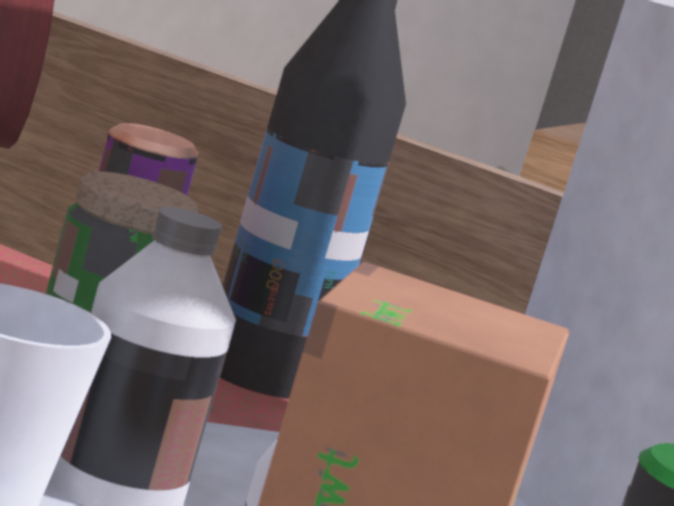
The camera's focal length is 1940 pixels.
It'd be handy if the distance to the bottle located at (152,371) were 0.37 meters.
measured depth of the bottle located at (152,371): 0.88 meters.
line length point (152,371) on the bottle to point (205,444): 0.15 meters.
